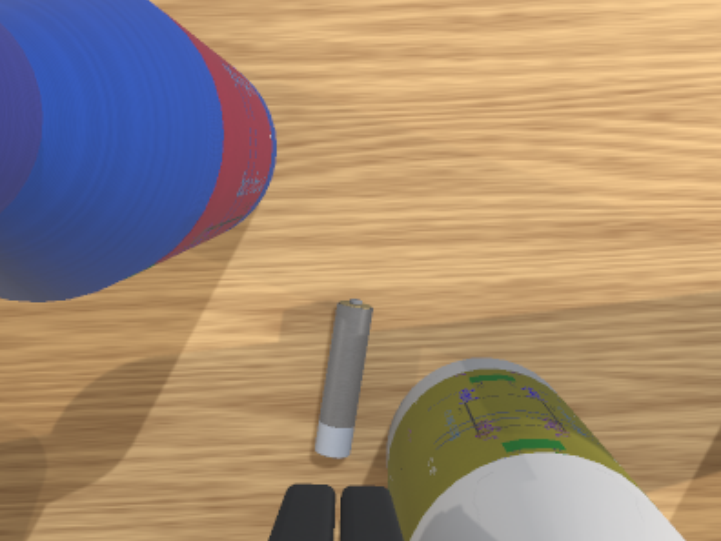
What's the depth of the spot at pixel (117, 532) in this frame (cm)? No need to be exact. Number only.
27

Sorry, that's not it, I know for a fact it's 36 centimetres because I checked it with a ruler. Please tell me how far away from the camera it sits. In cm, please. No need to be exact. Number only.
36

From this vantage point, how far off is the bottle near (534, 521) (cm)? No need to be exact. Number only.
21

